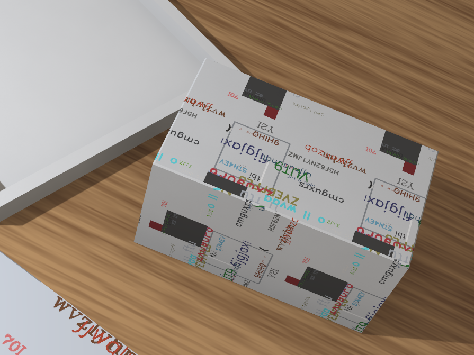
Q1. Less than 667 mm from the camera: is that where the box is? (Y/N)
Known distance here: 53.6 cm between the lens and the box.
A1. Y

